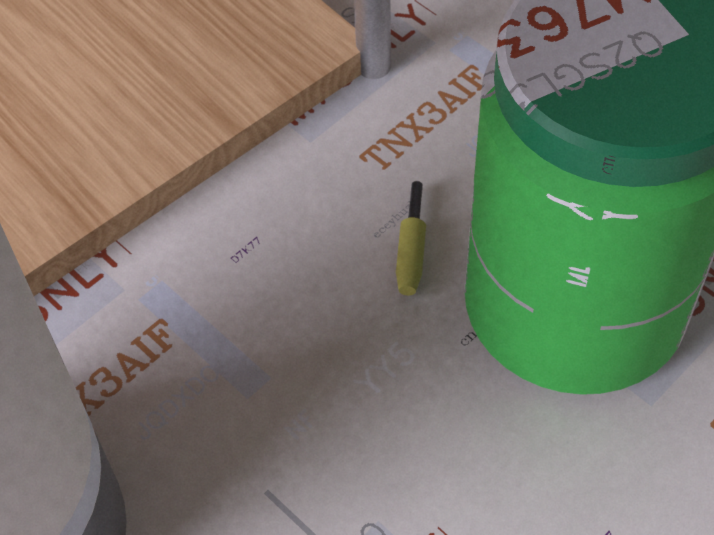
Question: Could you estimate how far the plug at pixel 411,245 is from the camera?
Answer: approx. 426mm

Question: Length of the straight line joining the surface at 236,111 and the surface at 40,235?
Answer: approx. 82mm

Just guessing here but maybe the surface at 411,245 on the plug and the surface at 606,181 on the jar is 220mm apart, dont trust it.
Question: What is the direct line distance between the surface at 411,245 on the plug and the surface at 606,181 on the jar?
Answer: approx. 124mm

